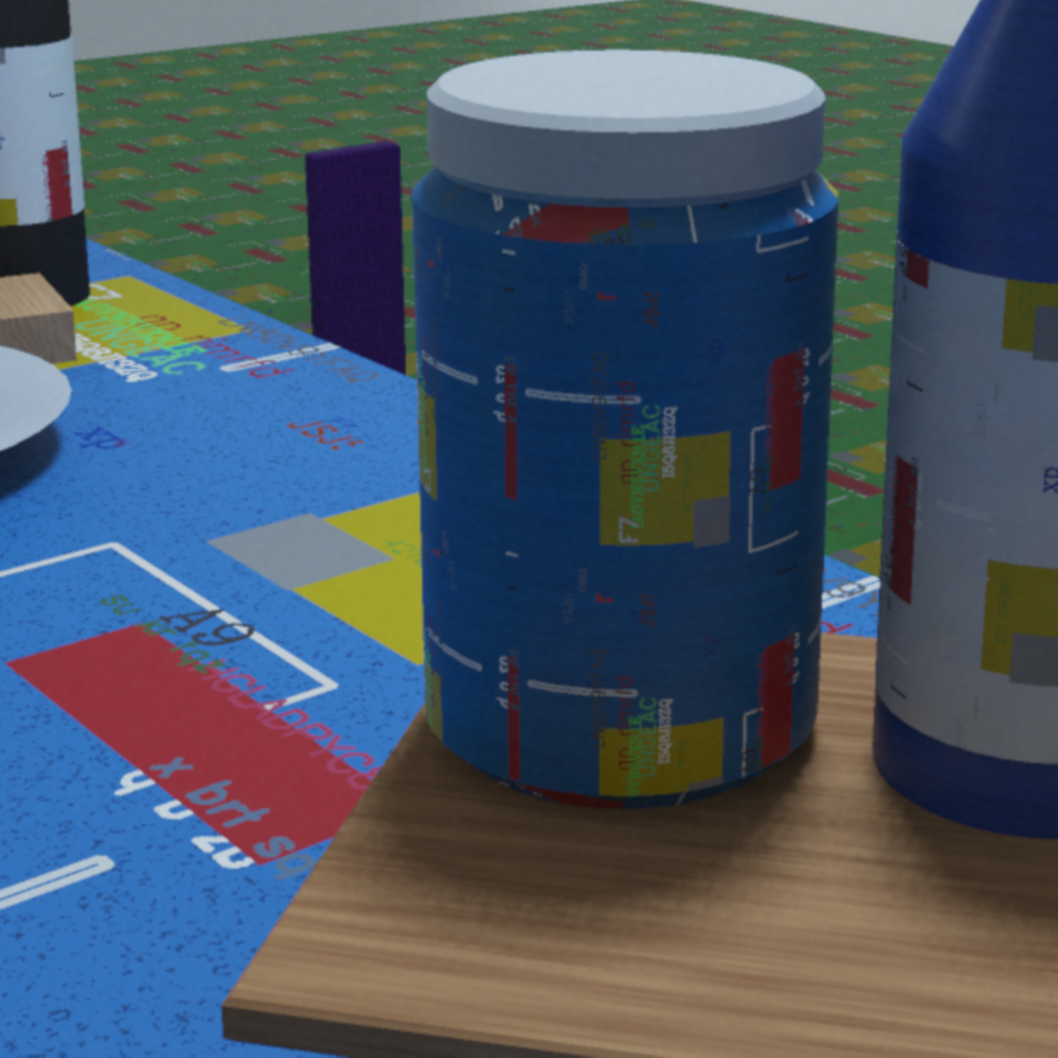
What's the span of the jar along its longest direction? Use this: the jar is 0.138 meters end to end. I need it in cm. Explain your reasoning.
Actual size = 13.8 cm (given)
Answer: 13.8 cm
